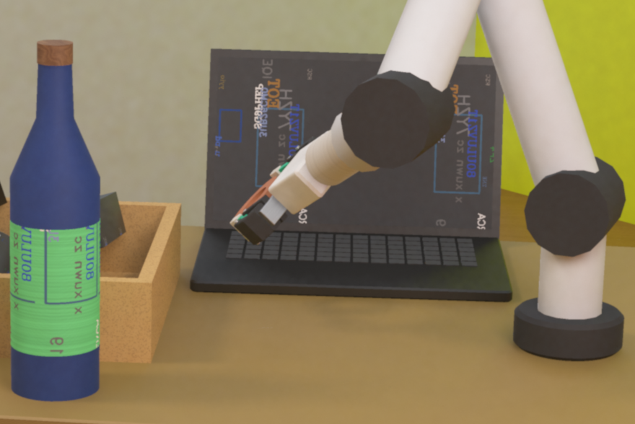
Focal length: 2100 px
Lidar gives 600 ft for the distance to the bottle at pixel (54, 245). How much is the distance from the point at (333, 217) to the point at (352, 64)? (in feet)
Roughly 0.6 ft.
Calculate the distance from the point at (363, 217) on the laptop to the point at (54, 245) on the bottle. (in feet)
approx 2.1 ft
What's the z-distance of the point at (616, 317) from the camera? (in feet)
The camera is 6.4 ft from the point at (616, 317).
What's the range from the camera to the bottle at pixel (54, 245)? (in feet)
It looks closer to 5.7 ft, so I'd double-check that 600 ft.
